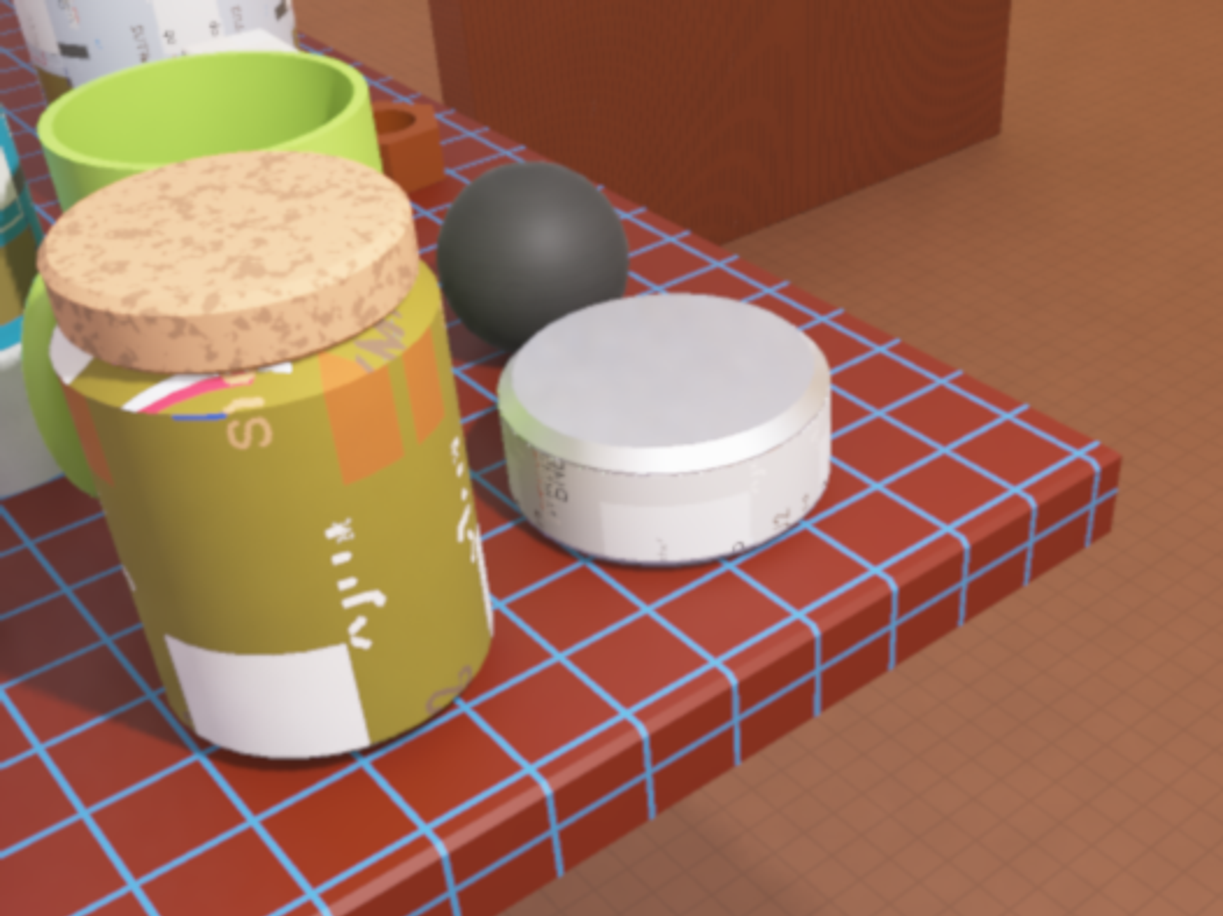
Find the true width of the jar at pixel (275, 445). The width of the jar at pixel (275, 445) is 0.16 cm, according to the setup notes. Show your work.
0.16 cm can't be right, so I'll go by the picture.
Distance from the camera ≈ 30.1 cm
Opposite edges: (105, 510), (455, 390)
Span in the image = √((455 - 105)² + (510 - 390)²) = 370 px
Focal length ≈ 1530 px
Physical span = distance from the camera × span in the image / focal length = 30.1 × 370 / 1530 = 7.3 cm
